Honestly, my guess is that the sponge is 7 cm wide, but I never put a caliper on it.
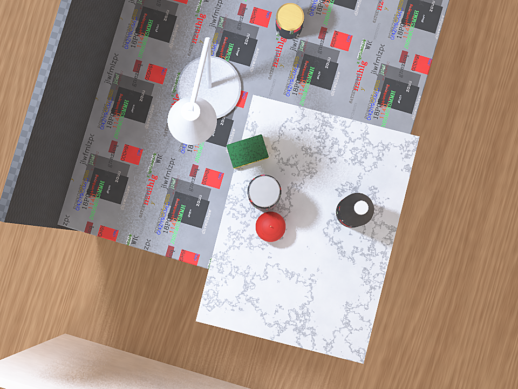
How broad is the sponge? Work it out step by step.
Distance from the camera ≈ 293.6 cm
Opposite edges: (244, 139), (251, 163)
Size in pixels = √((251 − 244)² + (163 − 139)²) = 25 px
Focal length ≈ 1220 px
Physical size = distance from the camera × size in pixels / focal length = 293.6 × 25 / 1220 = 6.0 cm
